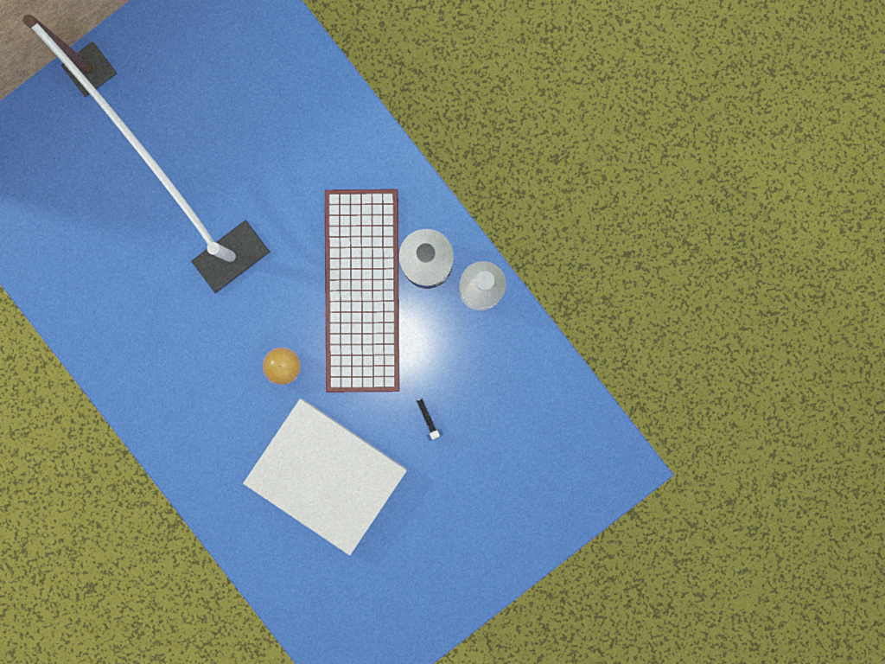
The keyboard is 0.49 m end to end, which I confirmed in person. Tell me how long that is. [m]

0.49m

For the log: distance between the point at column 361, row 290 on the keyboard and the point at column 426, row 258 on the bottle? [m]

0.44m

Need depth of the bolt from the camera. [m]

3.62m

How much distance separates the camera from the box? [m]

3.59m

